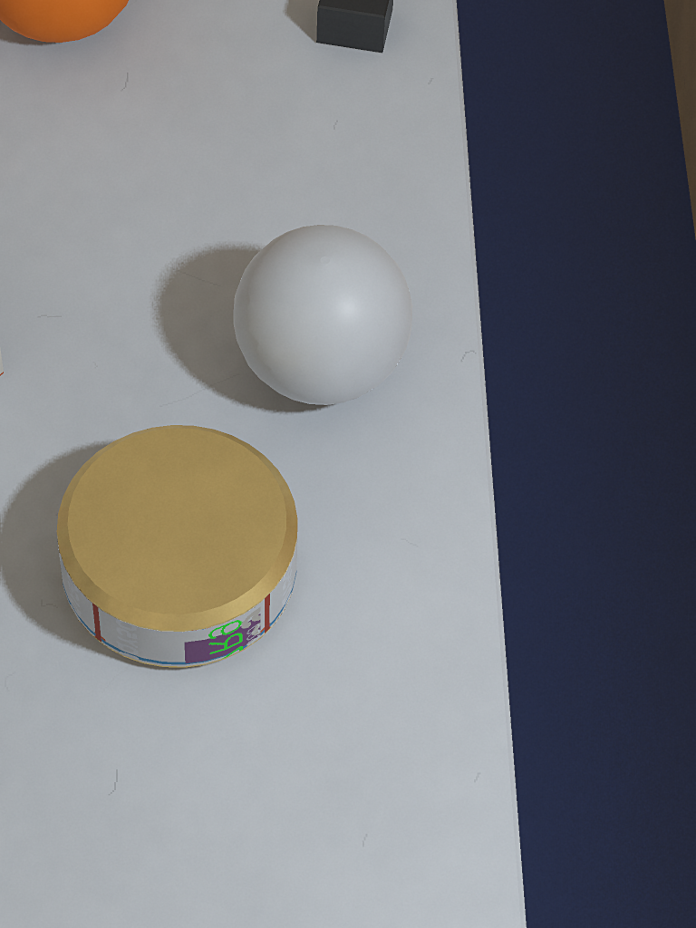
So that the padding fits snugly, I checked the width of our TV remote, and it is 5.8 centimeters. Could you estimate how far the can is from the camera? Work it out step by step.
Actual span ≈ 8.3 cm
Endpoints: (58, 546), (296, 546)
Span in pixels = 296 − 58 = 238 px
Focal length ≈ 2630 px
Distance from the camera = focal length × actual span ÷ span in pixels = 2630 × 8.3 ÷ 238 = 91.7 cm
